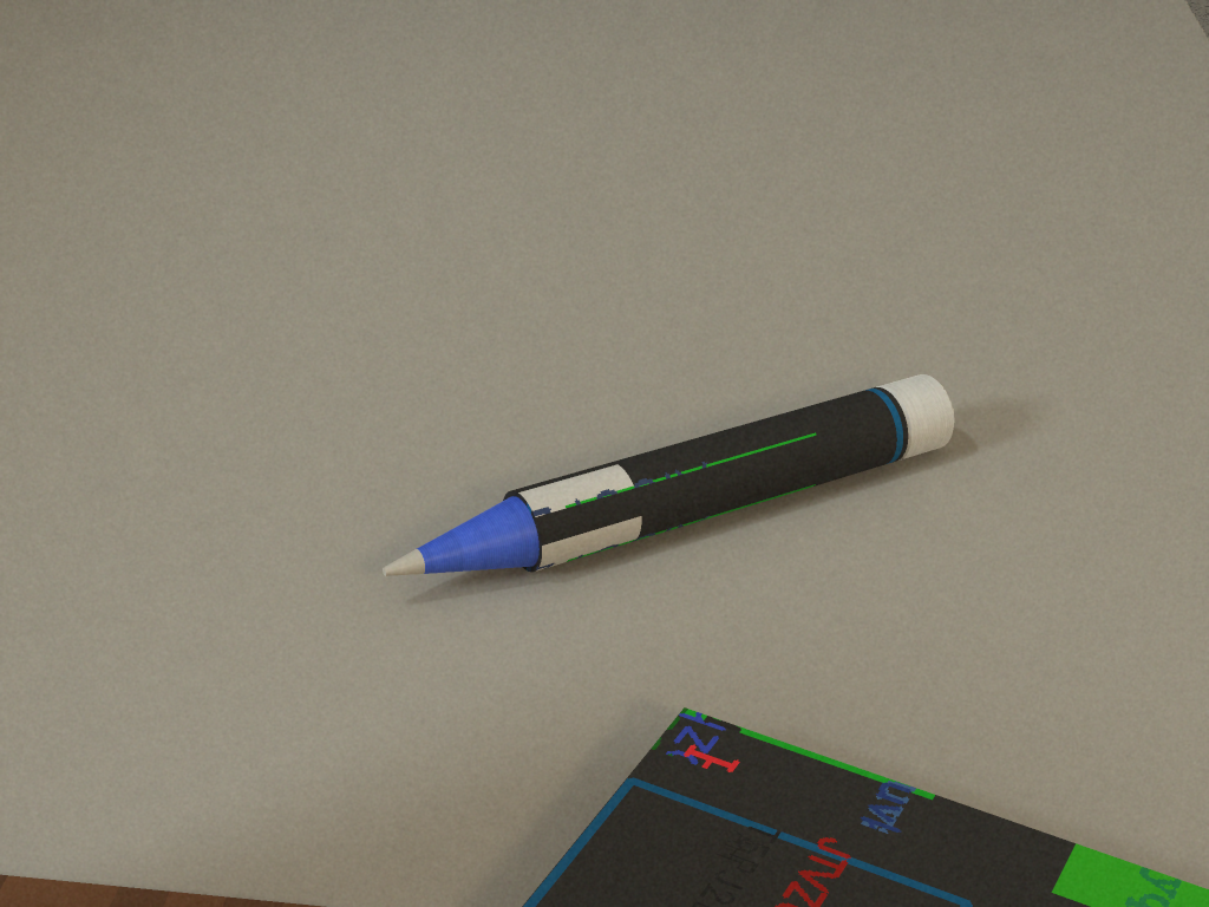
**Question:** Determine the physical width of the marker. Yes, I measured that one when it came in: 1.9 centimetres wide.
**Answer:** 1.9 centimetres

